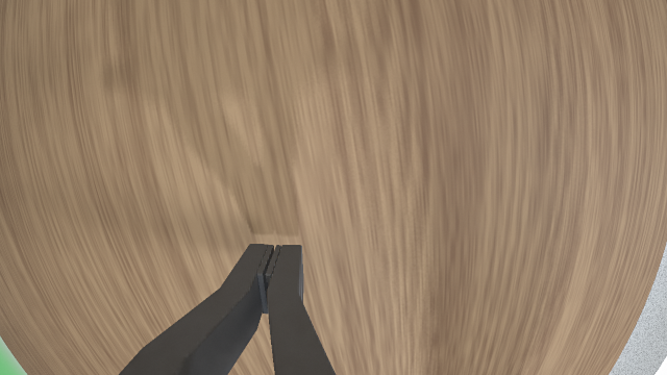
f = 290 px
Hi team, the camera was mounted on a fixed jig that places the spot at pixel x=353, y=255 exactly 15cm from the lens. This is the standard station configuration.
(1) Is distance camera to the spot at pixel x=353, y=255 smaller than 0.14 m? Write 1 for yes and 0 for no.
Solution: 0
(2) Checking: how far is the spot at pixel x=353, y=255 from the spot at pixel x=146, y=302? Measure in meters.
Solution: ~0.149 m.
